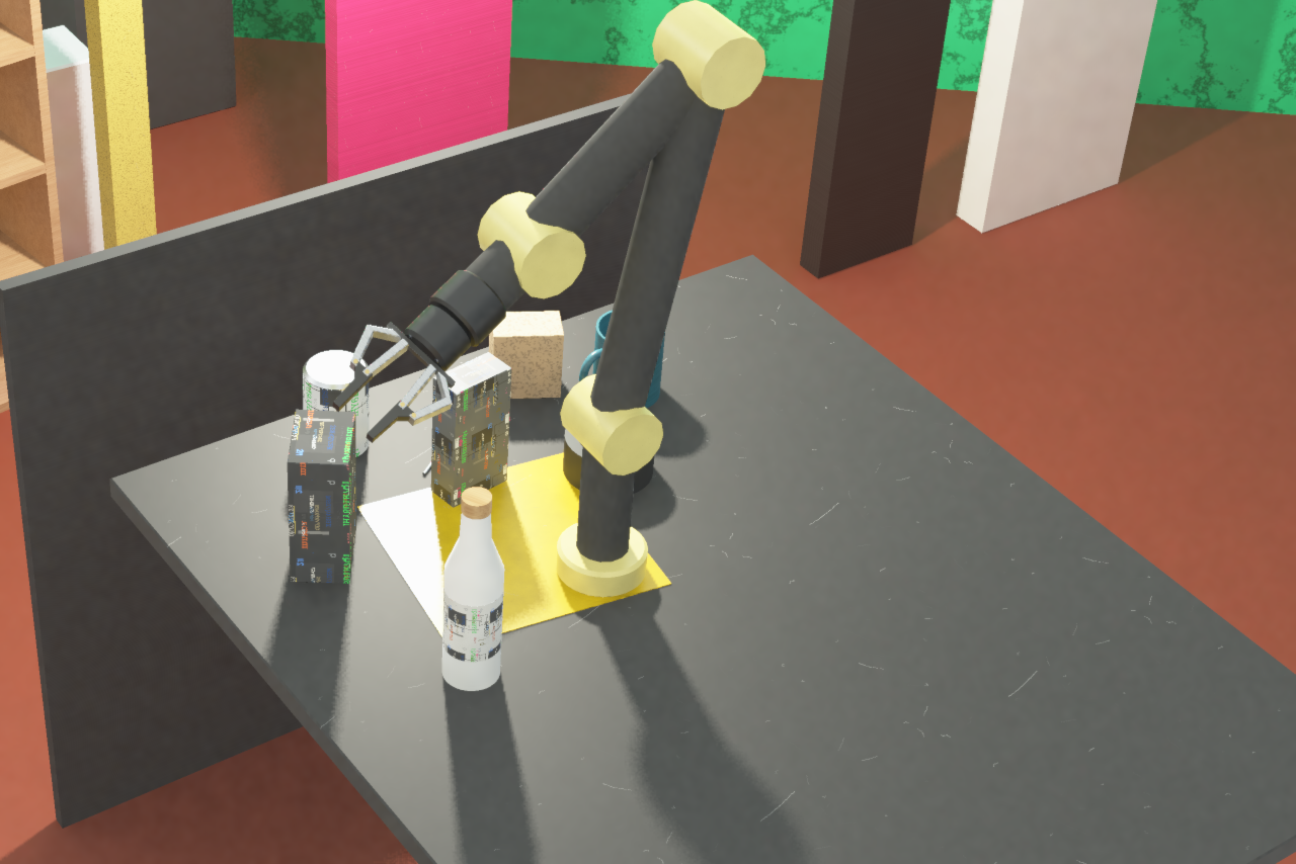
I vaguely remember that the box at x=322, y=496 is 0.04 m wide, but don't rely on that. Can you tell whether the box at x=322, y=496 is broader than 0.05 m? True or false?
True.
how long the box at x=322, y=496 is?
0.18 m.
